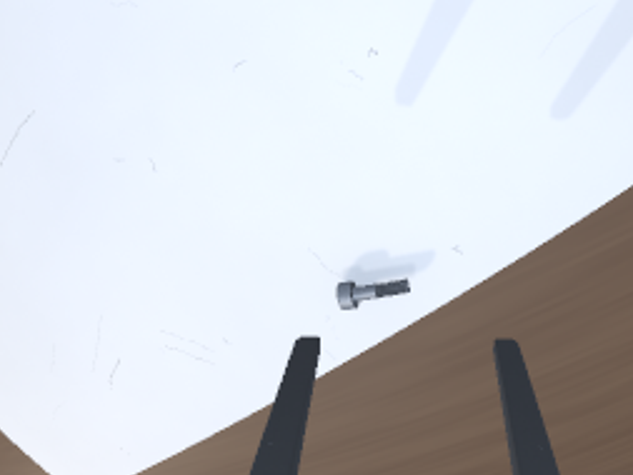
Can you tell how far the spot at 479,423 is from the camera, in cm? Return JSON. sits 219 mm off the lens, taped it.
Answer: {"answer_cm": 21.9}
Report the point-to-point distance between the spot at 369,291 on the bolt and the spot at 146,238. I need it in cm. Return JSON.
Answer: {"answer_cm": 8.4}
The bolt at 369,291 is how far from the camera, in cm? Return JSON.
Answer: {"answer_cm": 19}
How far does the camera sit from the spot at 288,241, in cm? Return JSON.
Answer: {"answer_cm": 19.6}
